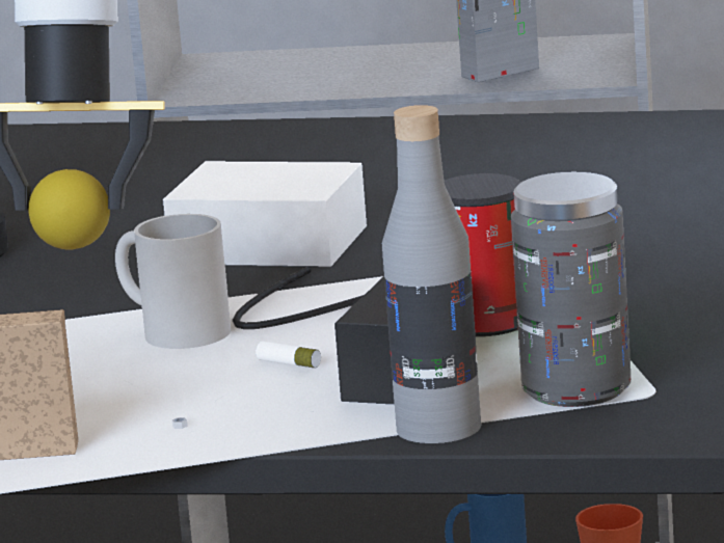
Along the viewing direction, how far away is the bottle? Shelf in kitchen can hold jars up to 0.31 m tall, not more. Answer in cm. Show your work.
Real size ≈ 5.9 cm
Edge pixels: (384, 277), (470, 271)
Apparent size = √((470 − 384)² + (277 − 271)²) = 86 px
Focal length ≈ 2980 px
Depth = focal length × real size / apparent size = 2980 × 5.9 / 86 = 204.4 cm
